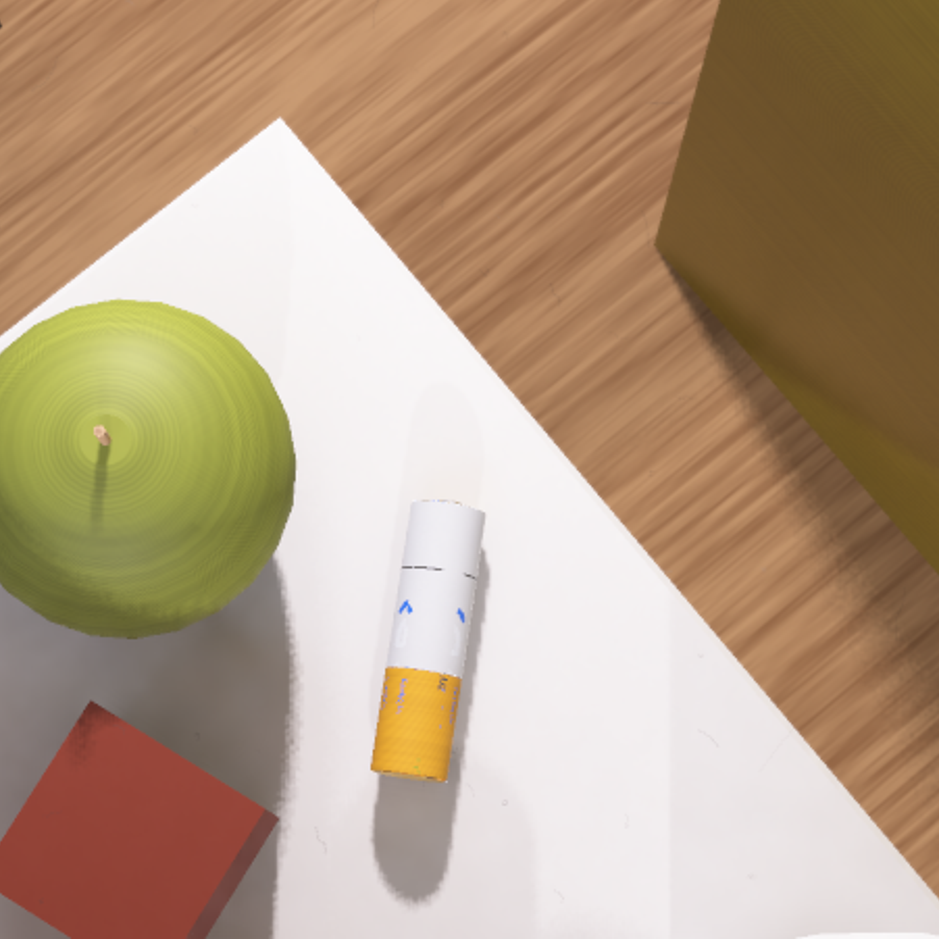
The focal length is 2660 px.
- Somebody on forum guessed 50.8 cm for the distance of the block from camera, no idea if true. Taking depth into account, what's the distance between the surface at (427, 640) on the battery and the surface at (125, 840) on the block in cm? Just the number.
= 8.6
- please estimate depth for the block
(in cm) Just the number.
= 58.8
